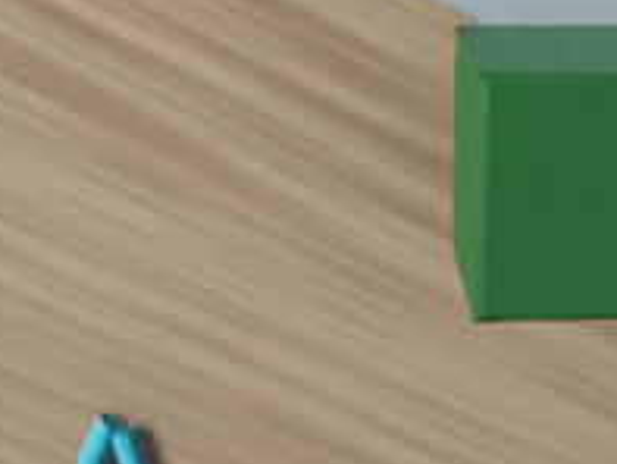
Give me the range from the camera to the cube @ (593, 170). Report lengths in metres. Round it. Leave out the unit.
0.17
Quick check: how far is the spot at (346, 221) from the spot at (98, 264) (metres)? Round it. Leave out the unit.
0.04
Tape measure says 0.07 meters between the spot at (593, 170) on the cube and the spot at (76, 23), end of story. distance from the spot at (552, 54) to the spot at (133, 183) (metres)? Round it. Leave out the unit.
0.06
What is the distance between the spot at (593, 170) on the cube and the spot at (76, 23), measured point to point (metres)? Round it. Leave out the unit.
0.07
